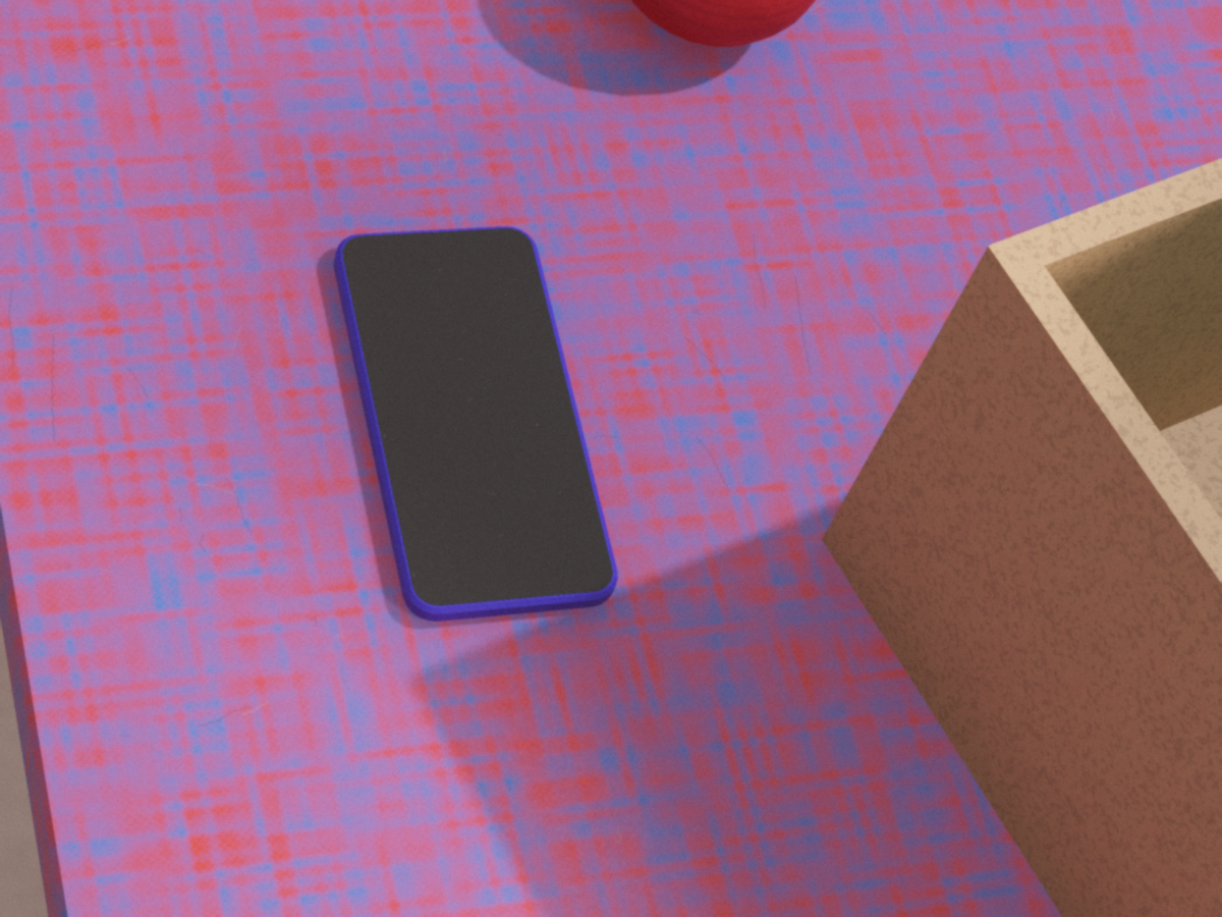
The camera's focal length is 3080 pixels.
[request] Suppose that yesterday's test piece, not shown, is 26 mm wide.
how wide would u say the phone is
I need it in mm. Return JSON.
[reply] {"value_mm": 71}
